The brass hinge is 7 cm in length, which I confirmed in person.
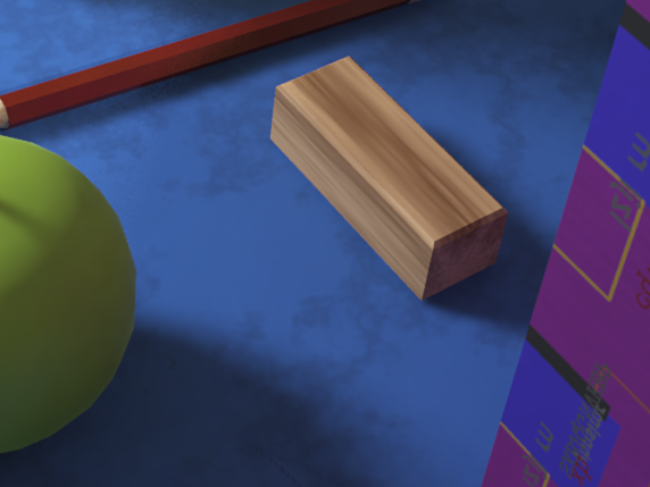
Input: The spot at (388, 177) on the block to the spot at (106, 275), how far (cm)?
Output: about 8.8 cm
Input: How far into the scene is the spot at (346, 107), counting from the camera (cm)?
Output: about 41.2 cm
